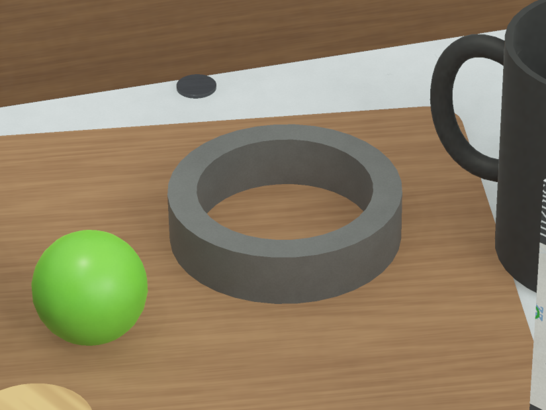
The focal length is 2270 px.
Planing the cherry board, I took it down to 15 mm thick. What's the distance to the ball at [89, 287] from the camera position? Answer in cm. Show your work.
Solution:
Actual size ≈ 4.6 cm
Edge pixels: (32, 287), (147, 287)
Size in pixels = 147 − 32 = 115 px
Depth = focal length × actual size / size in pixels = 2270 × 4.6 / 115 = 90.8 cm
